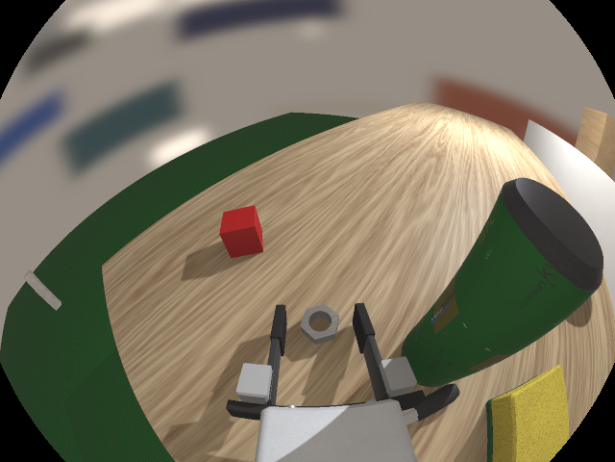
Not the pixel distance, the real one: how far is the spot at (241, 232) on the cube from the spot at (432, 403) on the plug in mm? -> Around 210 mm.
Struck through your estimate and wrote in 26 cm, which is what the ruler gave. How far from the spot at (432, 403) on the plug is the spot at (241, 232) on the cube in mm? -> 260 mm.
